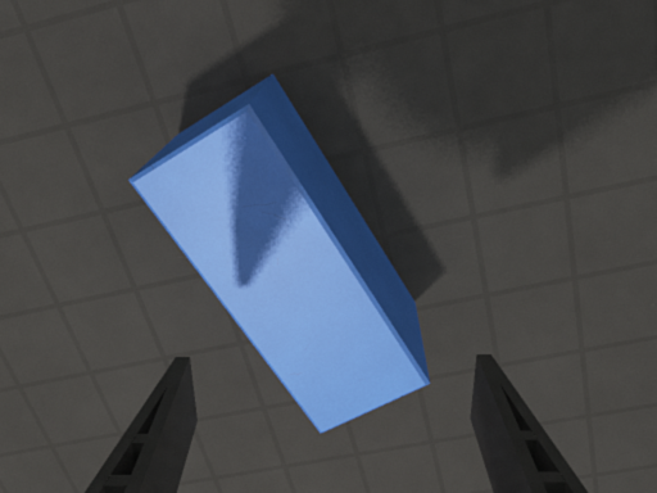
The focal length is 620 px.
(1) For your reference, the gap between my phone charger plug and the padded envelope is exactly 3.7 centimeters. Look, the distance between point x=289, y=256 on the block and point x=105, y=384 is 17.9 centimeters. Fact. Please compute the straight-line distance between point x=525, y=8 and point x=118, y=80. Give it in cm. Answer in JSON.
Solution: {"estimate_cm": 18.3}
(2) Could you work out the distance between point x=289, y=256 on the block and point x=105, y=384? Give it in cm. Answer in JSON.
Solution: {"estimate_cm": 17.9}
